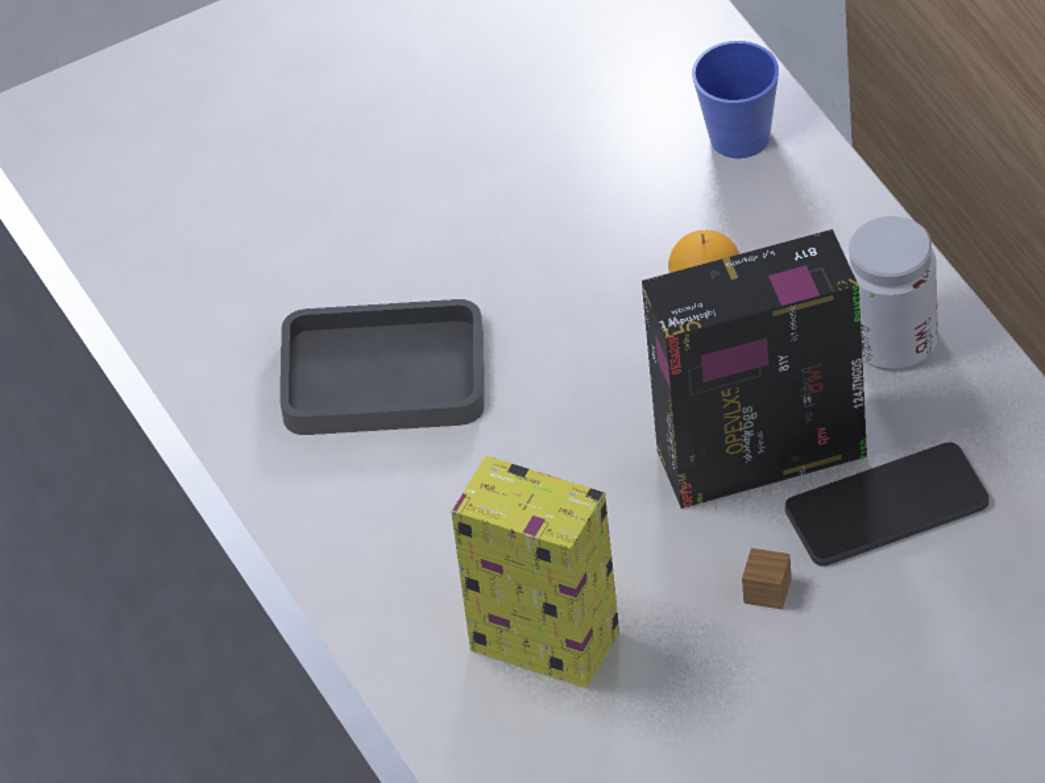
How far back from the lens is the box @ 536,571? Approximately 13.2 feet
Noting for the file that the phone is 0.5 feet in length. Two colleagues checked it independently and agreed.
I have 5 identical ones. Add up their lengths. 2.5 feet
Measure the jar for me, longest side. Approximately 0.4 feet
